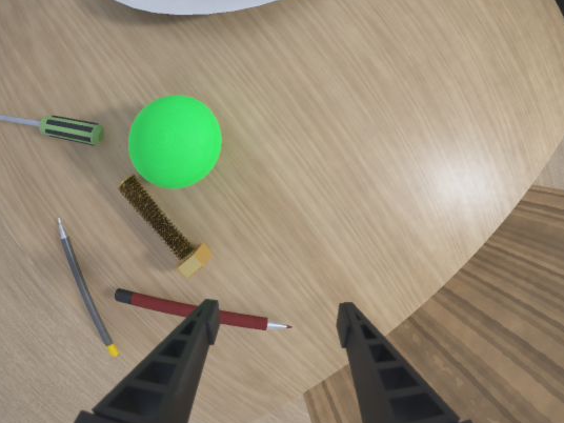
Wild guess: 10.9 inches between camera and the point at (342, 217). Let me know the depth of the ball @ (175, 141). 5.2 inches
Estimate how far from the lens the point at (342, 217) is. 8.3 inches
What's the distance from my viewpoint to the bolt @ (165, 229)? 6.8 inches
